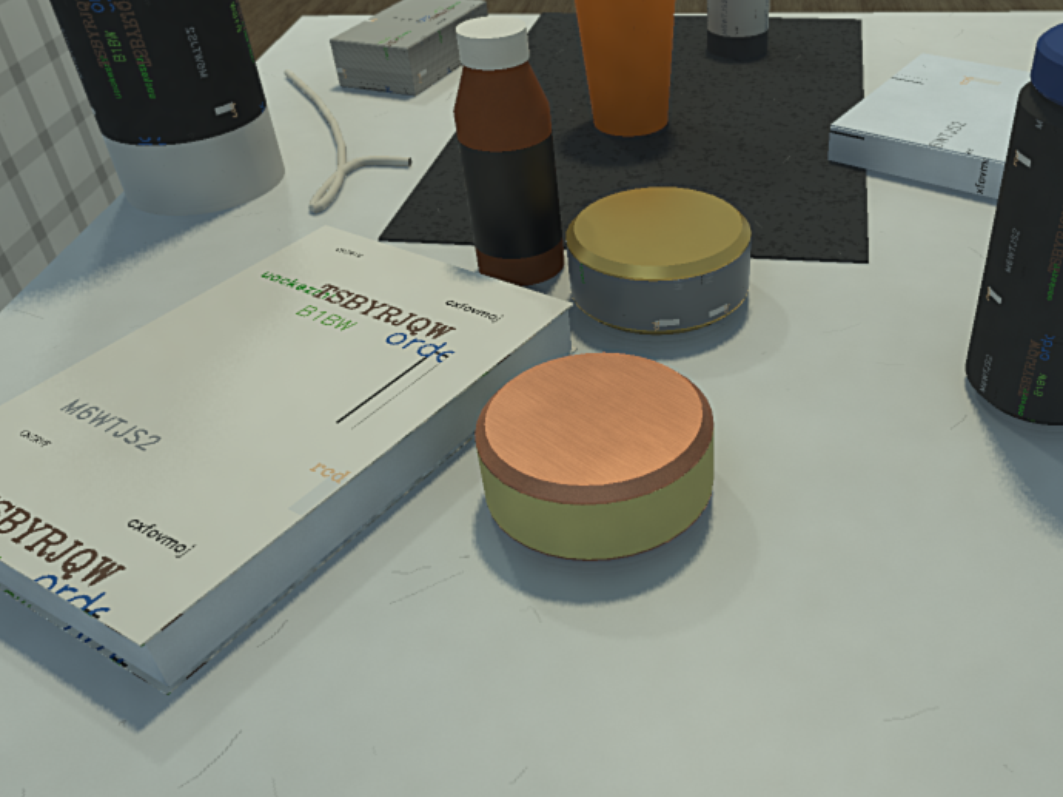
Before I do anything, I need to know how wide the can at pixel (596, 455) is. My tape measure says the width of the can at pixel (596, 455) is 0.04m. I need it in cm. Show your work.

Actual span ~ 4.0 cm (your figure)
Answer: 4.0 cm
